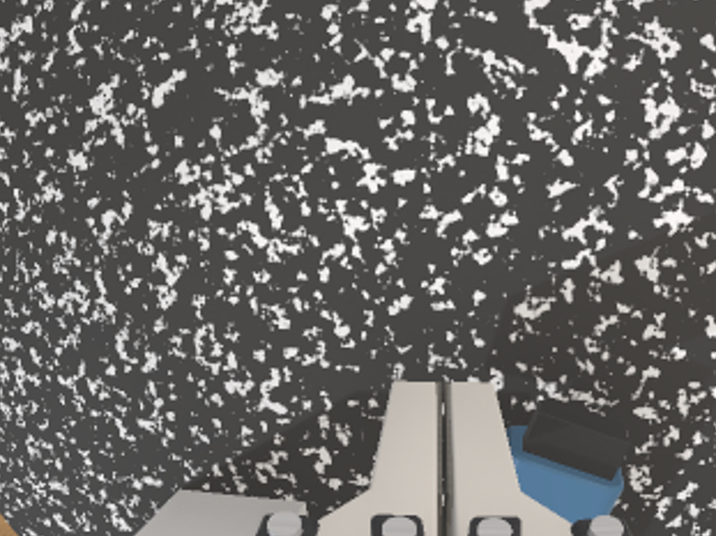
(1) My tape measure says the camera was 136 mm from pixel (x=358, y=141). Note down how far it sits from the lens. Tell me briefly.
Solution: The distance between the lens and pixel (x=358, y=141) is 136 mm.
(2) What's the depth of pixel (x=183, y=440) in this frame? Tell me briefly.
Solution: Along the camera's viewing axis, pixel (x=183, y=440) is 166 mm out.
